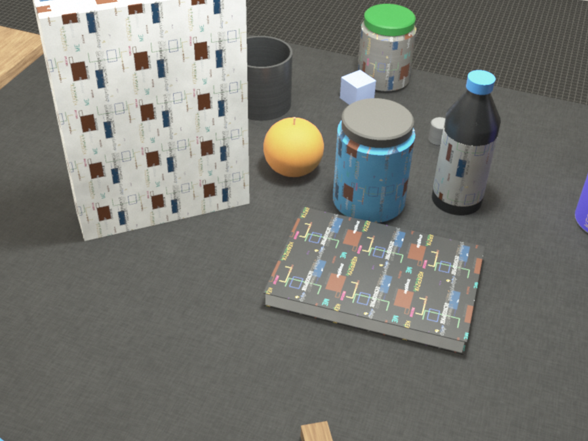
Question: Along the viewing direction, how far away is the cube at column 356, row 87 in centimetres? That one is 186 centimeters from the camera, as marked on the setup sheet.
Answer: 186 centimeters.

